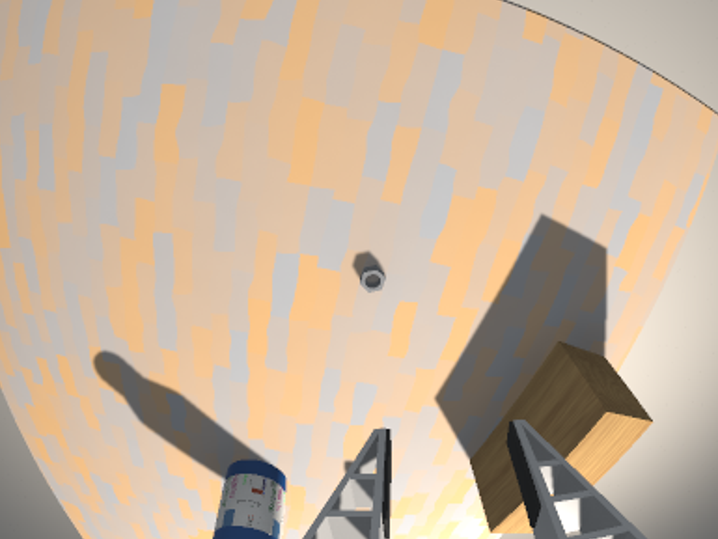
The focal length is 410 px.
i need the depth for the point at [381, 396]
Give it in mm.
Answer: 272
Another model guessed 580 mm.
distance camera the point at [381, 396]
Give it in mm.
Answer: 272
